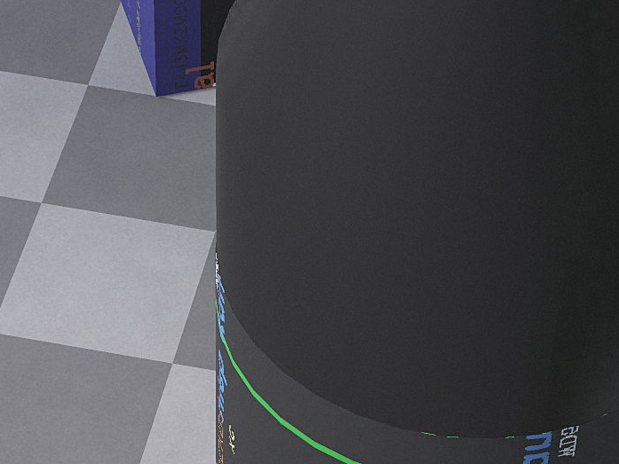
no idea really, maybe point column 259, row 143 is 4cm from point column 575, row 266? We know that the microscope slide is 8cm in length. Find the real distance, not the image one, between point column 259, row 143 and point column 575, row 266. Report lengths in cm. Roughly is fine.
The Euclidean distance from point column 259, row 143 to point column 575, row 266 measures 5cm.
